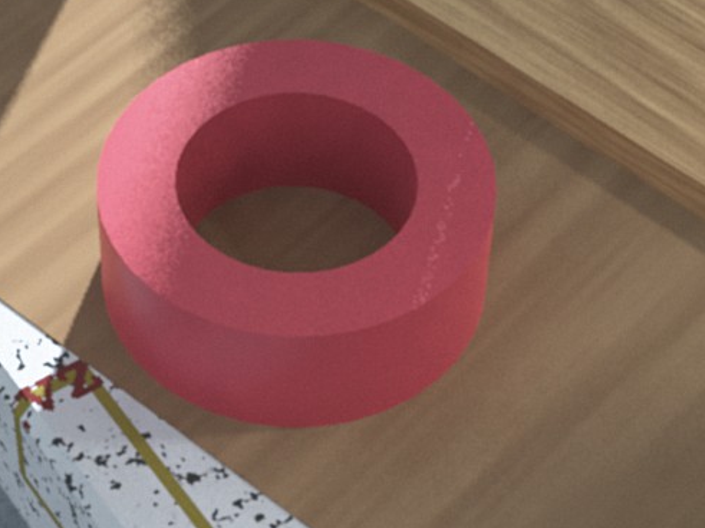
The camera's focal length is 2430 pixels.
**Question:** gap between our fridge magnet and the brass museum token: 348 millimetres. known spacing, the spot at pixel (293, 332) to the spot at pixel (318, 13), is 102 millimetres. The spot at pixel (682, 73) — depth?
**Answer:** 453 millimetres

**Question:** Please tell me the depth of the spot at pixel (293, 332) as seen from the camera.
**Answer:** 389 millimetres

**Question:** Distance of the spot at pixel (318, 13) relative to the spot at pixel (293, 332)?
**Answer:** 102 millimetres

